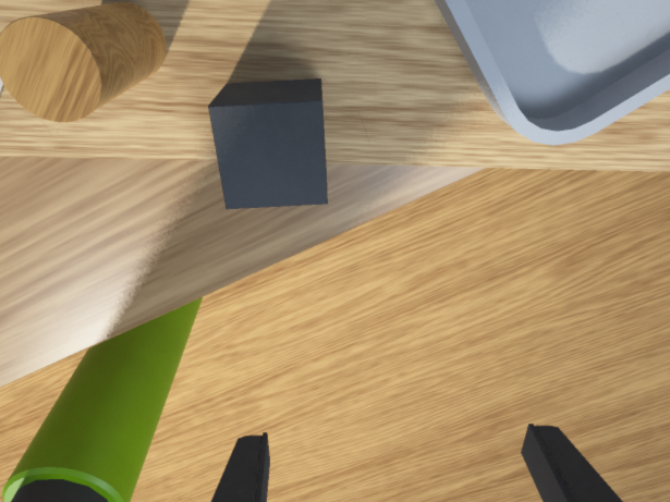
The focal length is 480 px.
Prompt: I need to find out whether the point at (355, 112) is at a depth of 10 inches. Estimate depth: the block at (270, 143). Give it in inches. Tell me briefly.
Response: Somewhere near 7.9 inches.

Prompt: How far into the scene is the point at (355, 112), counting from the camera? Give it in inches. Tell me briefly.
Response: Maybe 9.5 inches.

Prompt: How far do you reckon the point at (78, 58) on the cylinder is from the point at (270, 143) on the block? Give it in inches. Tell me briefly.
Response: ~2.9 inches

